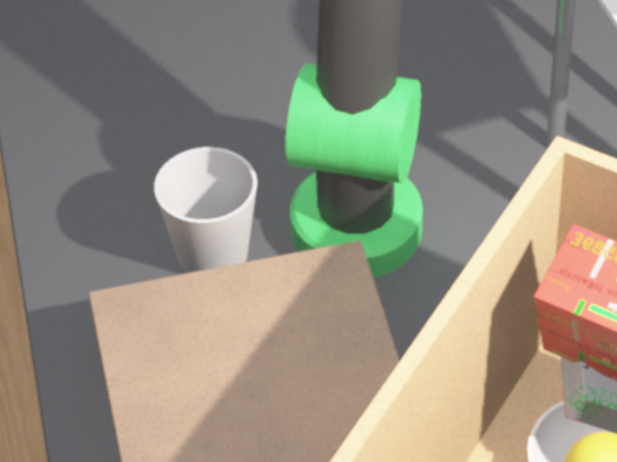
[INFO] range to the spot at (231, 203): 1.7 m
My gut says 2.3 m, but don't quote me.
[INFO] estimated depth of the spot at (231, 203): 1.7 m
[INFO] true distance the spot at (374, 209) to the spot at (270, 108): 0.2 m
